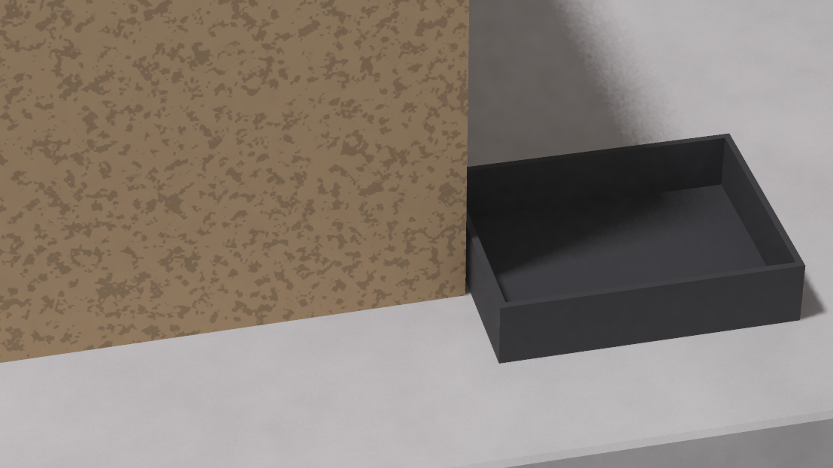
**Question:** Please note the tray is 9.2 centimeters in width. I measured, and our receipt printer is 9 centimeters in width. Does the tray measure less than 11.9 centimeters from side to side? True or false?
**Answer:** true

